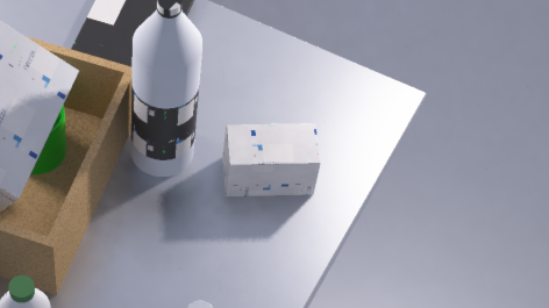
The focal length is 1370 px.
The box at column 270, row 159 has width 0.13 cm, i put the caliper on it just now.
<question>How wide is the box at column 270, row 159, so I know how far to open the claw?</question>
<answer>That 0.13 cm doesn't fit this picture. I'd estimate 0.13m.</answer>
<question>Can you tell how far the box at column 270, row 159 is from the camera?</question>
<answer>1.81m</answer>
